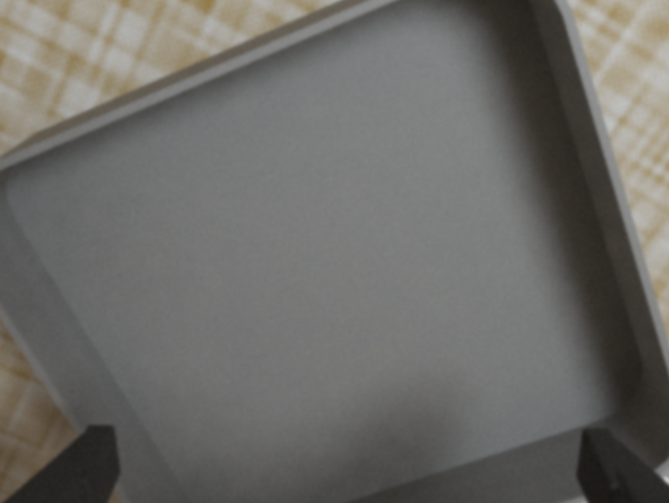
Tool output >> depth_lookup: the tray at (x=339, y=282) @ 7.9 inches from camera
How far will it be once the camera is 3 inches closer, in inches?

4.9 inches

